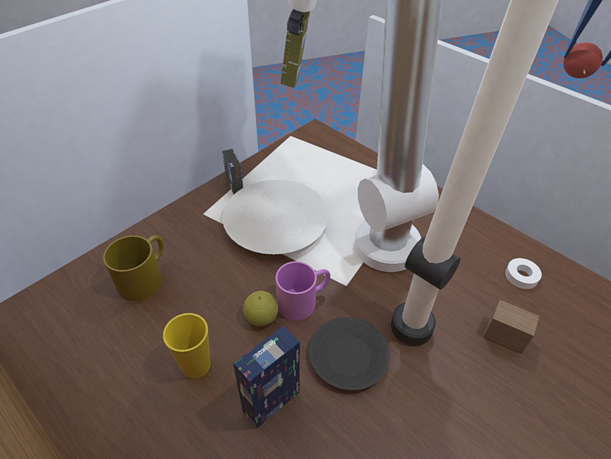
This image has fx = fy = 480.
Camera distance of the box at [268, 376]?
27 inches or so.

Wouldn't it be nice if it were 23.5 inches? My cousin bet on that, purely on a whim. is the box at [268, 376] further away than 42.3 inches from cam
No.

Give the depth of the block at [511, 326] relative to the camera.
I'd estimate 33.1 inches.

